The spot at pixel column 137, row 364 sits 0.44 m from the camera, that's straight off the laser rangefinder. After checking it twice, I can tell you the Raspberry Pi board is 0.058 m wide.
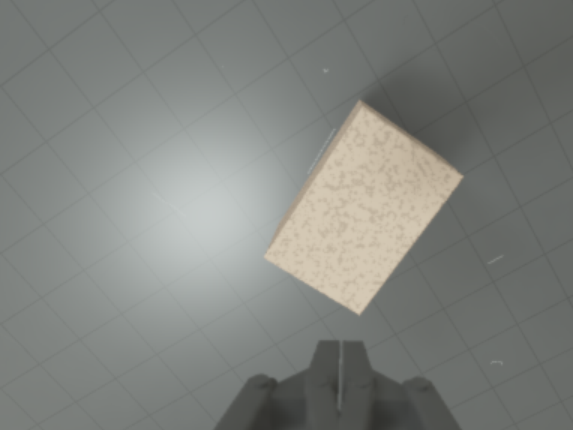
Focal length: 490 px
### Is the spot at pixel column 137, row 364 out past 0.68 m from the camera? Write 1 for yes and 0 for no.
0

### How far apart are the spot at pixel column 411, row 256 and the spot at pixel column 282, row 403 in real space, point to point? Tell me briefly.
0.26 m

